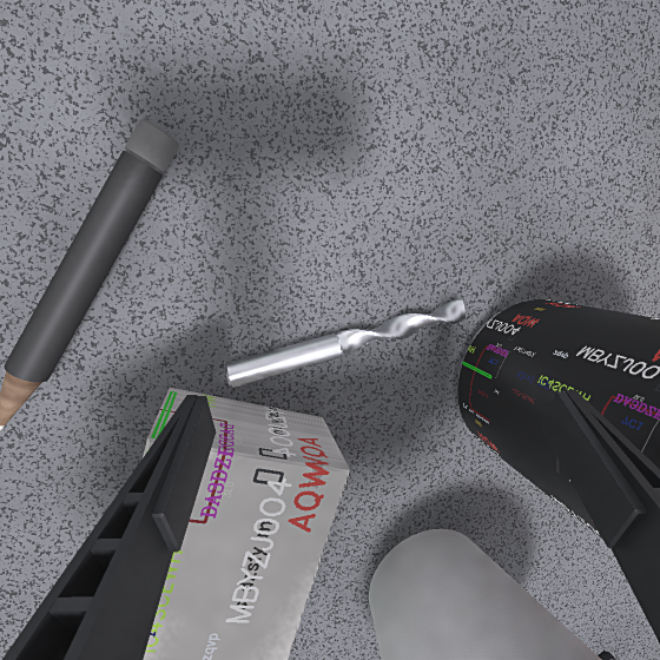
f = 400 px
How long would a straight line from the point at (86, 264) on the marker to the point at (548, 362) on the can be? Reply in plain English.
Roughly 15.3 centimeters in a straight line.
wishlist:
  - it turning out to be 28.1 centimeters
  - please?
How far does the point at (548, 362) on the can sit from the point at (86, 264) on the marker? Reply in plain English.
Around 15.3 centimeters.
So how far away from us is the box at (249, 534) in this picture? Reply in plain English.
Somewhere near 12.4 centimeters.
